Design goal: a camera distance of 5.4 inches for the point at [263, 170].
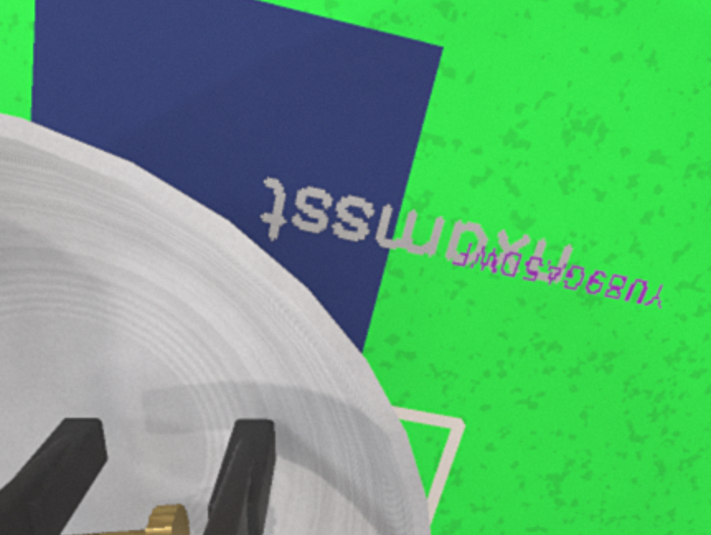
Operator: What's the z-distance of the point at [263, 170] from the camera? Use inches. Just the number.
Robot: 5.1
